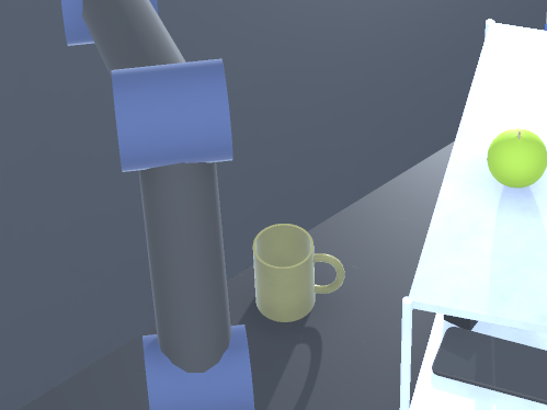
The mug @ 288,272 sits 2.33 m from the camera.
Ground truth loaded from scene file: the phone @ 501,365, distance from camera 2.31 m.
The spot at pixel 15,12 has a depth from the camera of 2.39 m.
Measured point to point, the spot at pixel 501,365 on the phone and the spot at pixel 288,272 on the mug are 0.27 m apart.
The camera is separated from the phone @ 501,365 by 2.31 m.
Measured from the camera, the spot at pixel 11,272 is 2.67 m away.
